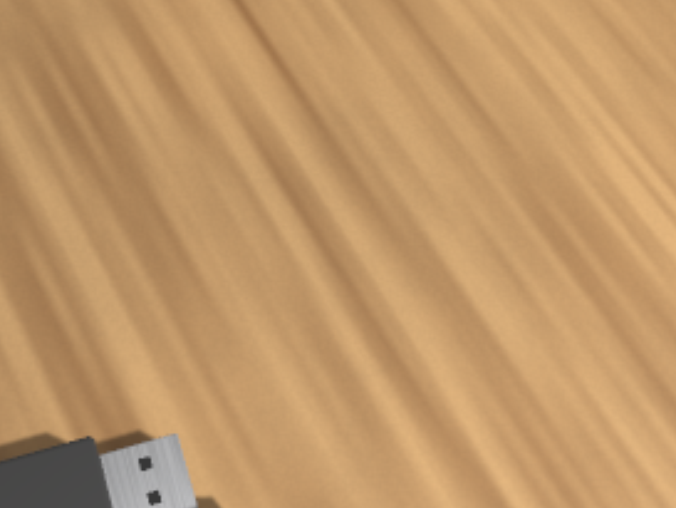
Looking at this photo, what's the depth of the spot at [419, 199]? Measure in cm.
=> The depth is 22.7 centimeters.
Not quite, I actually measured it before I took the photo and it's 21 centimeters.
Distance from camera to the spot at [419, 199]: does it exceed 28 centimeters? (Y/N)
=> N.
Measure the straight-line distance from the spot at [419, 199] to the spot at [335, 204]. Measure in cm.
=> I get 1.4 centimeters.
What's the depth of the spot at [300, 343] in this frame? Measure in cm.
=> 19.6 centimeters from the camera.
